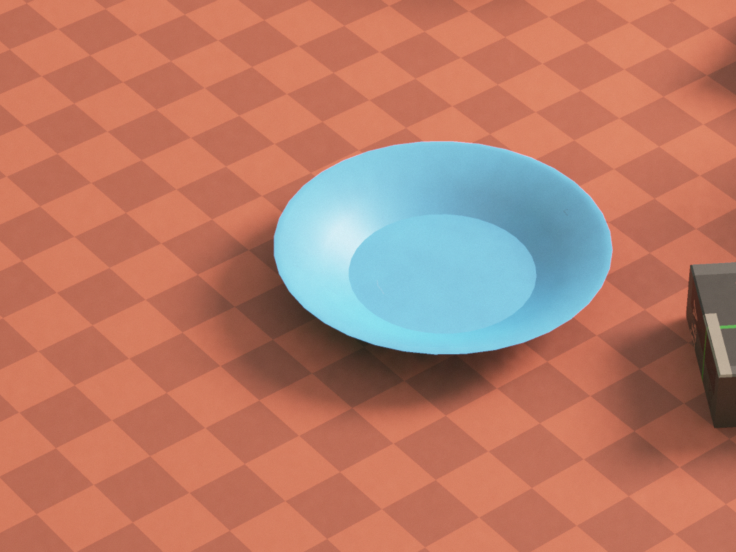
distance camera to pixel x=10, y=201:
1.42 m
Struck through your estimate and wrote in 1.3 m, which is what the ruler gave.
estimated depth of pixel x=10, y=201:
1.3 m
